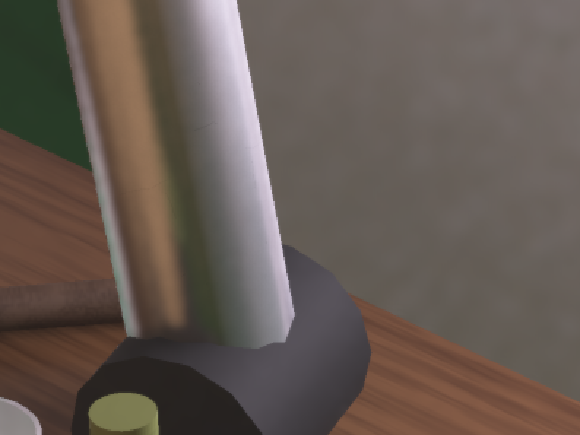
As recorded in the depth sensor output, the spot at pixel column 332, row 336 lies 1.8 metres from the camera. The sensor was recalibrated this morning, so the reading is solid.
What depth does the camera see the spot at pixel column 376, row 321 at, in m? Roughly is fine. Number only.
2.1
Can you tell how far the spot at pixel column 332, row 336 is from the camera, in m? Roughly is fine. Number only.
1.8
